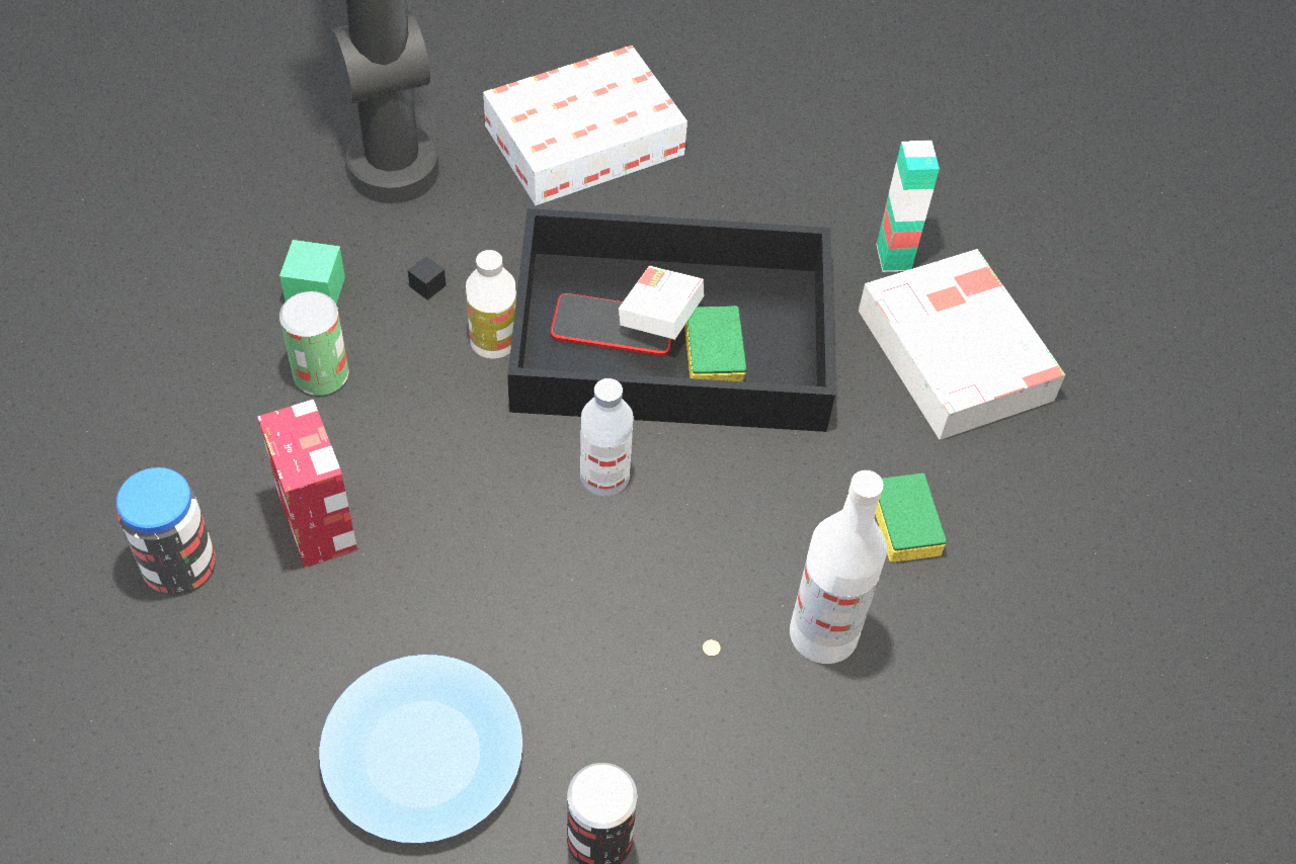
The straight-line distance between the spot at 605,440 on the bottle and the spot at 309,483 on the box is 1 foot.
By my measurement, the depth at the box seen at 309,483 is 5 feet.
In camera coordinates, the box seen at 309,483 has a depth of 5 feet.
